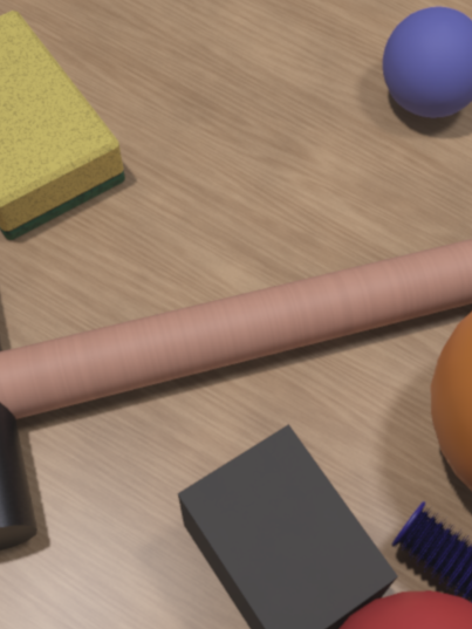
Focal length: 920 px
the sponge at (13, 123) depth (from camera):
0.377 metres
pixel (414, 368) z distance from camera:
0.357 metres
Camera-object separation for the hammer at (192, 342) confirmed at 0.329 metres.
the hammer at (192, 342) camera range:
0.329 metres
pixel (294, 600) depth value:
0.272 metres
